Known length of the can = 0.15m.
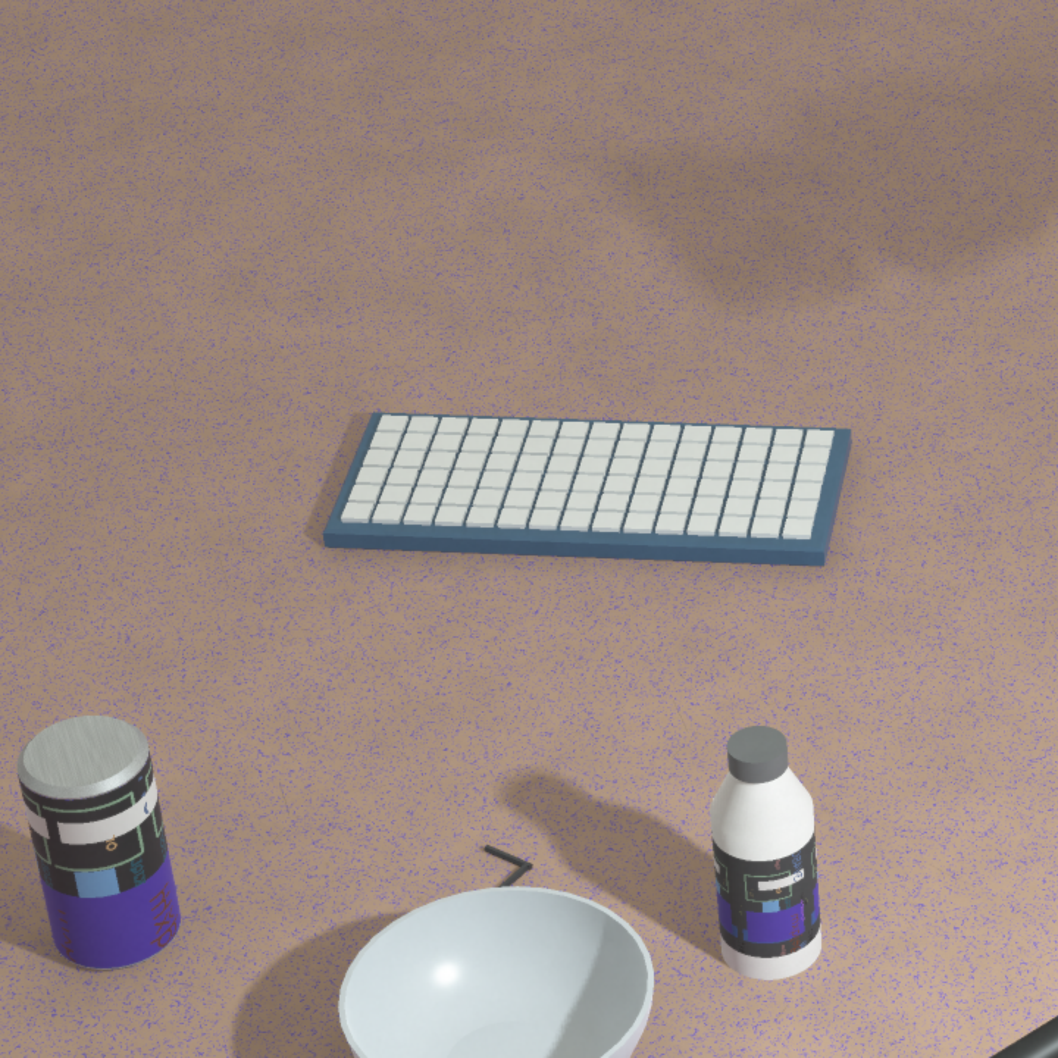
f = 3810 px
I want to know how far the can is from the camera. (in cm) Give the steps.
True size = 15.0 cm (from the question)
Edge pixels: (75, 717), (122, 967)
Size in the image = √((122 − 75)² + (967 − 717)²) = 254 px
Depth = focal length × true size ÷ size in the image = 3810 × 15.0 ÷ 254 = 225.0 cm
